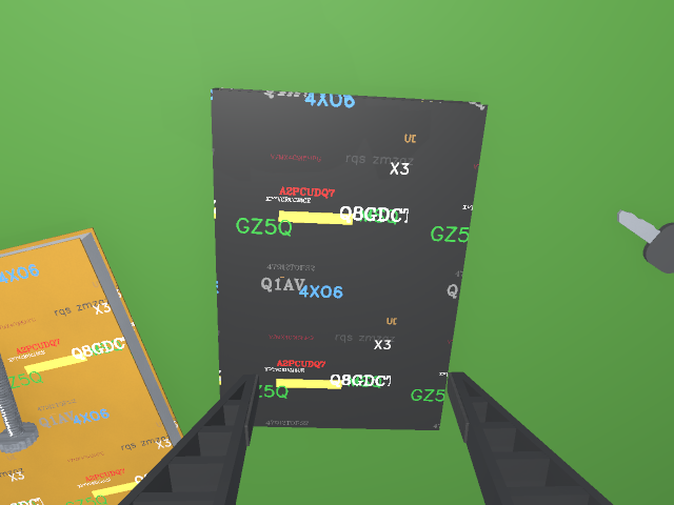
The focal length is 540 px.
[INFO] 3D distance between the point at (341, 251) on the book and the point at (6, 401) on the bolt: 0.19 meters
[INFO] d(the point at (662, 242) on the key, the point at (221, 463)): 0.27 meters
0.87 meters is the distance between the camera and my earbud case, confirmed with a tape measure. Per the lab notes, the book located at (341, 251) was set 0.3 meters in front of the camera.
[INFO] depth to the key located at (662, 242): 0.32 meters
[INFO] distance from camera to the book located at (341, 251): 0.3 meters
